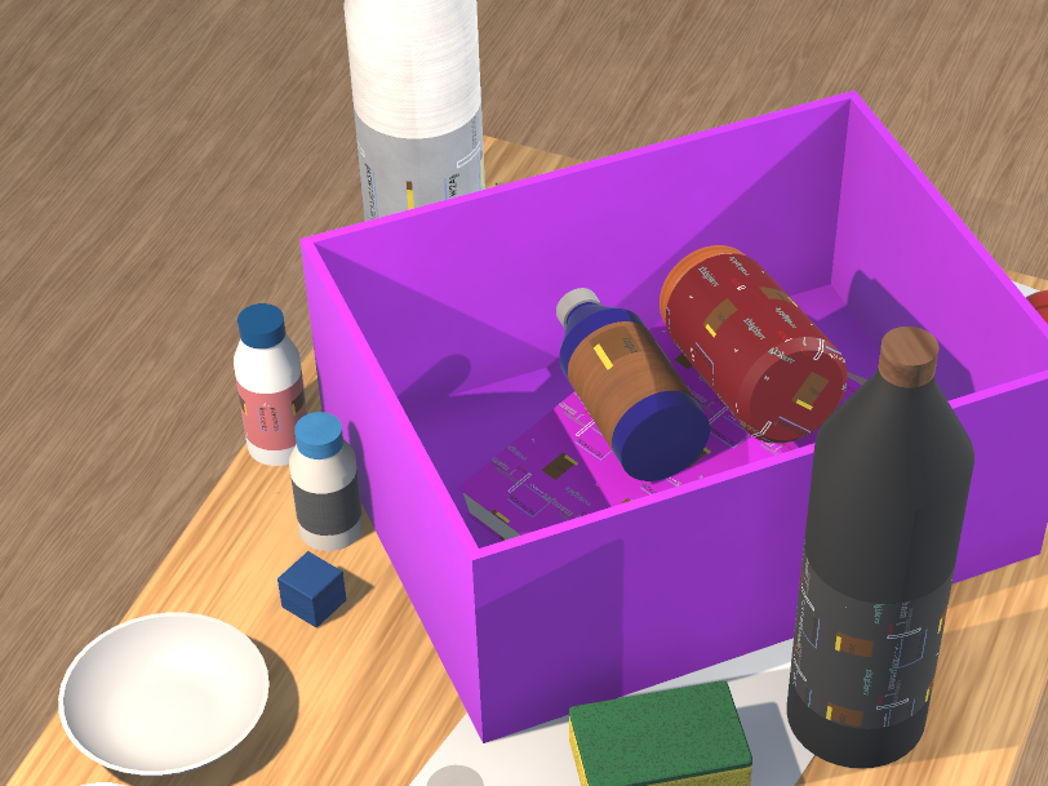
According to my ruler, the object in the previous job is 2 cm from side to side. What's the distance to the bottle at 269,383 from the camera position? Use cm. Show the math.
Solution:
Real span ≈ 4.2 cm
Endpoints: (238, 389), (302, 380)
Span in the image = √((302 − 238)² + (389 − 380)²) = 65 px
Focal length ≈ 2260 px
Depth = focal length × real span / span in the image = 2260 × 4.2 / 65 = 146.0 cm
